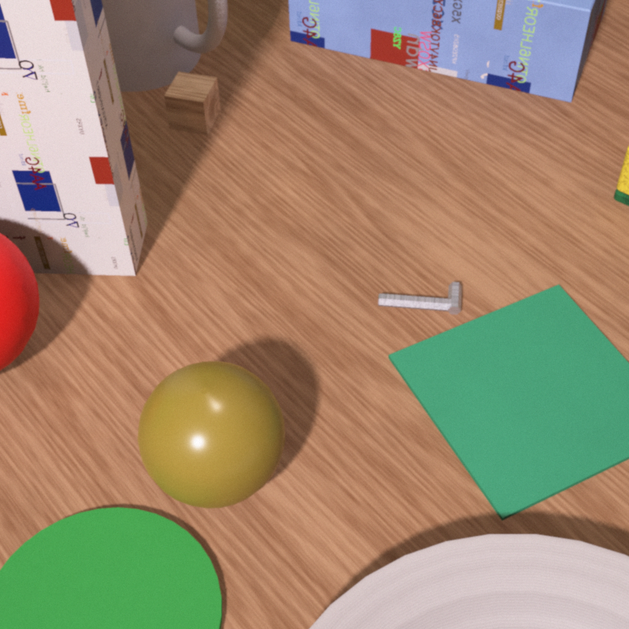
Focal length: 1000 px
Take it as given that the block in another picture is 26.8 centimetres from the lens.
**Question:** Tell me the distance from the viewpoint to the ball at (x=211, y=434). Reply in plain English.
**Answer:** The distance between the lens and the ball at (x=211, y=434) is 36.1 centimetres.

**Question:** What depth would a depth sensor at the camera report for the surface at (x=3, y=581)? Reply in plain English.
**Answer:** The surface at (x=3, y=581) is at a depth of 37.8 centimetres.

